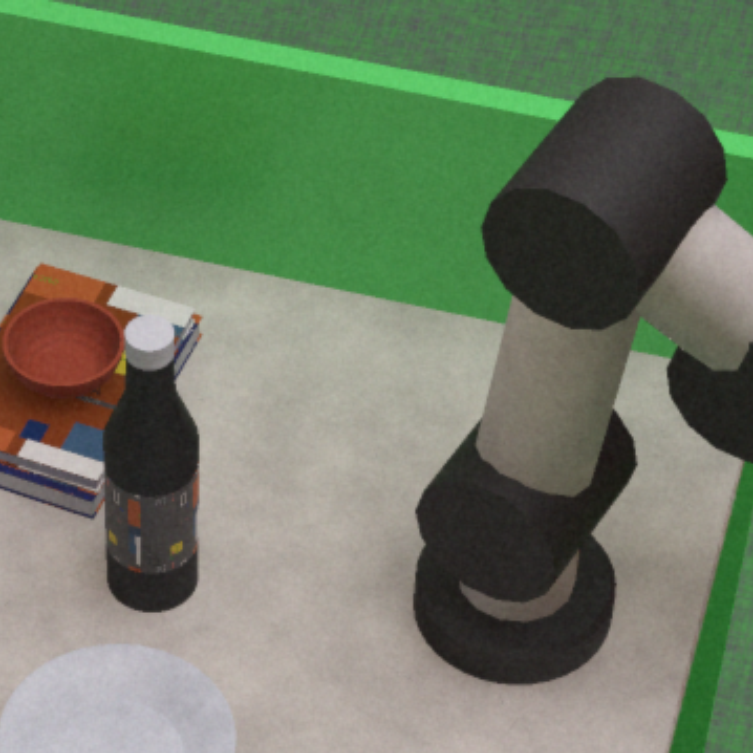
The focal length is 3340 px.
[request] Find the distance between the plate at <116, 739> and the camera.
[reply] It's about 2.1 metres away.
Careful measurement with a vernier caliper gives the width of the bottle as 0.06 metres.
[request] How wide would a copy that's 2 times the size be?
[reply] That comes to 0.12 metres.
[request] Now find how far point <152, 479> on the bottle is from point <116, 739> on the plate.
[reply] Straight line: 0.17 metres.
